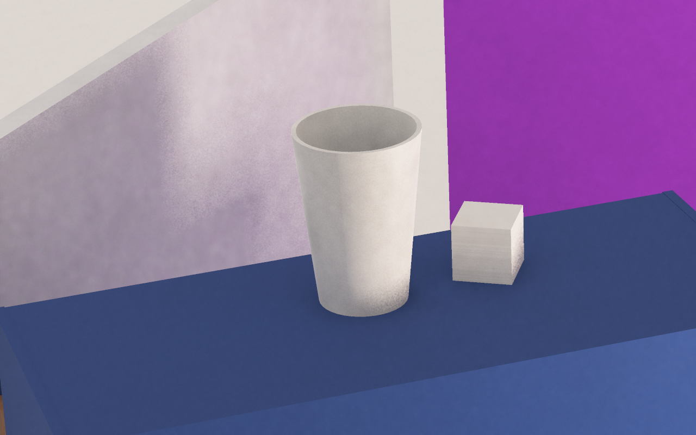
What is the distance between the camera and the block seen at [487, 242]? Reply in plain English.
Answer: About 1.69 metres.
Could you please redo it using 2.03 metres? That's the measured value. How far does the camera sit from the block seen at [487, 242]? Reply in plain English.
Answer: It's 2.03 metres away.
